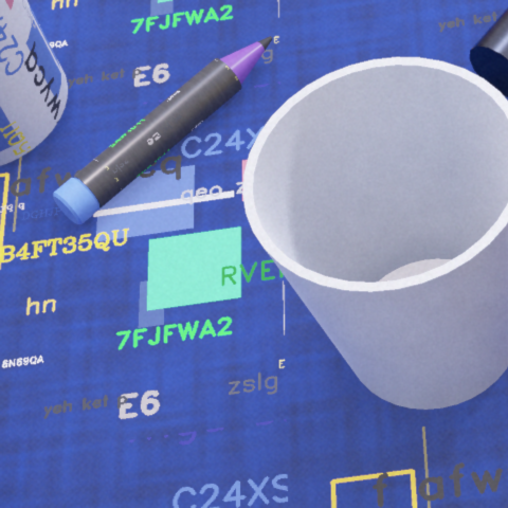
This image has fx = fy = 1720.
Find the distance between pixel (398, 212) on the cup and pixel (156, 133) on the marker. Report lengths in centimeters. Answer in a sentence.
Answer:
A straight line from pixel (398, 212) on the cup to pixel (156, 133) on the marker would be 11.4 centimetres long.
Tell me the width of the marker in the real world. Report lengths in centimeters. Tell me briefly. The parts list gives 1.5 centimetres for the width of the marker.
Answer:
The width across the marker works out to 1.5 centimetres.
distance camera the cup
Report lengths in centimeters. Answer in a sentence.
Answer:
Relative to the camera, the cup sits at a depth of 58.7 centimetres.
